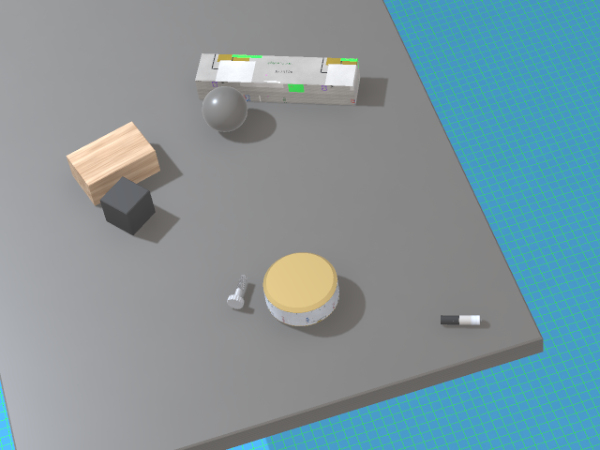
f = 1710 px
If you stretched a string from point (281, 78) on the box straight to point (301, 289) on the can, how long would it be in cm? 33 cm
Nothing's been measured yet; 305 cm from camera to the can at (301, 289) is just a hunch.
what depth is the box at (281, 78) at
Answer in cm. 213 cm
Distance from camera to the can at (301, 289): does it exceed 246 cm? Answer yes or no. no
